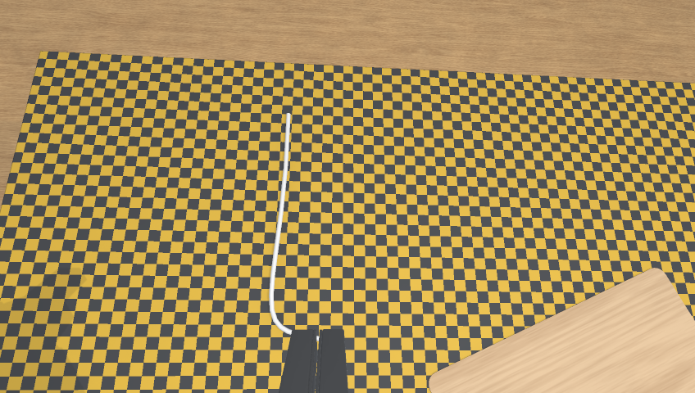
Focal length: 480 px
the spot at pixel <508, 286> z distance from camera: 44.1 cm
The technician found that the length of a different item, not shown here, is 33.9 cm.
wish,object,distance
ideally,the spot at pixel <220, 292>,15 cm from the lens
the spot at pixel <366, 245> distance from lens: 44.3 cm
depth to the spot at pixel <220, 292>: 41.7 cm
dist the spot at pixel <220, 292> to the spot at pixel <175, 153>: 14.1 cm
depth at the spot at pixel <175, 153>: 45.6 cm
